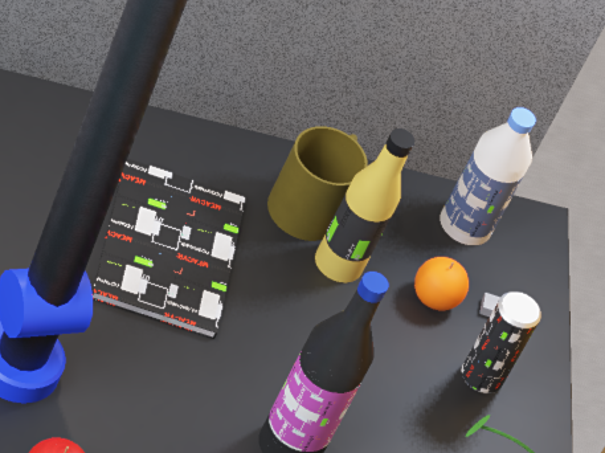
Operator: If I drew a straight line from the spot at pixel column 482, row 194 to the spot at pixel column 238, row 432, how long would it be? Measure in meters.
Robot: Approximately 0.46m
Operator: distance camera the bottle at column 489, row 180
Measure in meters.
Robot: Approximately 4.92m
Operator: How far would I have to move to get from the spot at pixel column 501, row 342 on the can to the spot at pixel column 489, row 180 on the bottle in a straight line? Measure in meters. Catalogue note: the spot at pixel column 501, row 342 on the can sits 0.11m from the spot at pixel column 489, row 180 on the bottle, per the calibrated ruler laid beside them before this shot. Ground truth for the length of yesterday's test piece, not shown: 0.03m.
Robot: 0.11m
